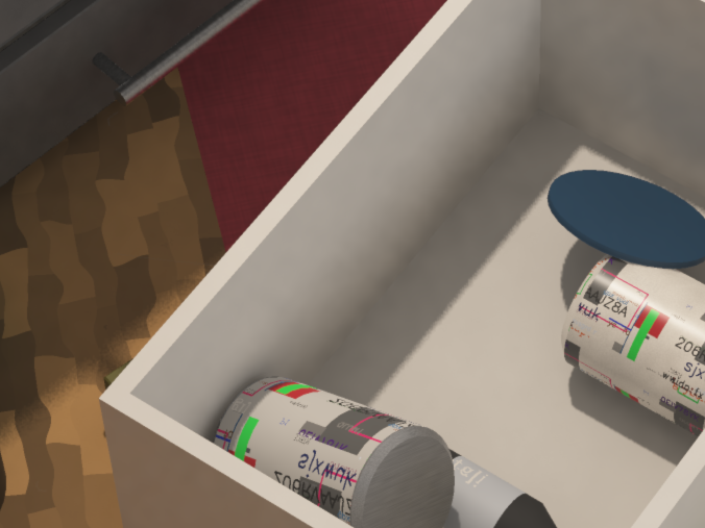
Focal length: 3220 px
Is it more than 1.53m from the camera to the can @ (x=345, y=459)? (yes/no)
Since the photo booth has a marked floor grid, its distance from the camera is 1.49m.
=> no
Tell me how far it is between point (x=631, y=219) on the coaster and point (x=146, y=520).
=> 0.3m
